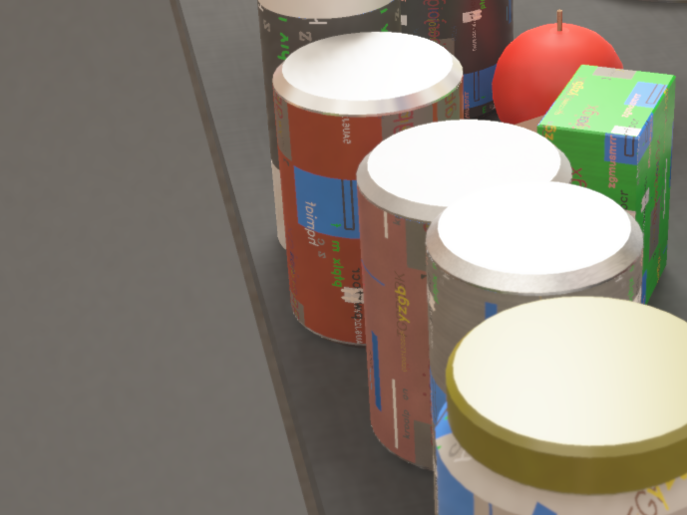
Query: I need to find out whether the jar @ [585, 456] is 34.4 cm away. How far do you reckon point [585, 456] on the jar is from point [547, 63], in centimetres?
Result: 42.1 cm
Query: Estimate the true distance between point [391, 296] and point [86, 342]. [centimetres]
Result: 175.6 cm
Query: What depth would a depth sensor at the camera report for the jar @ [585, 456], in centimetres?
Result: 38.9 cm
